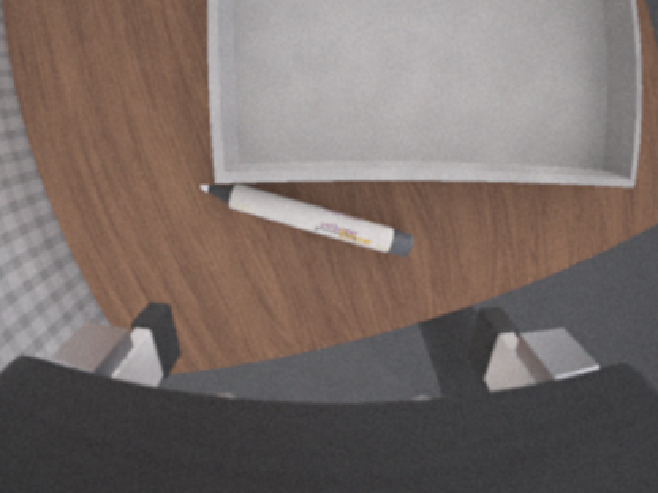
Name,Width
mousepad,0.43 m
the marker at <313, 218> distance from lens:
0.22 m
